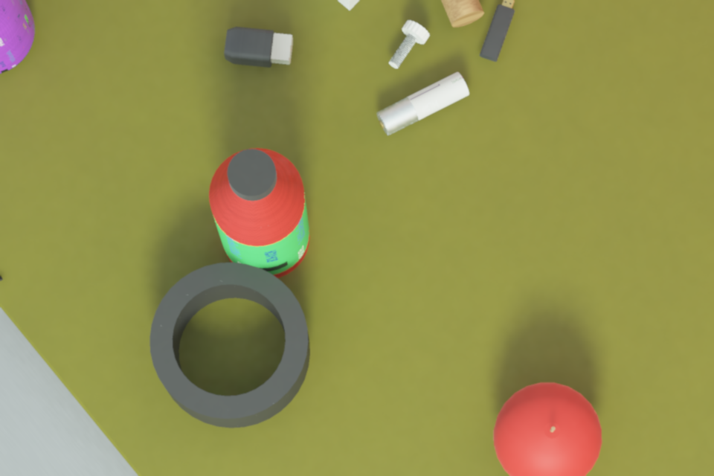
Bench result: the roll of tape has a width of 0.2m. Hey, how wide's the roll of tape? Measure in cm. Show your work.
Real size ≈ 20.0 cm (given)
There's nothing to calculate: the width is 20.0 cm.
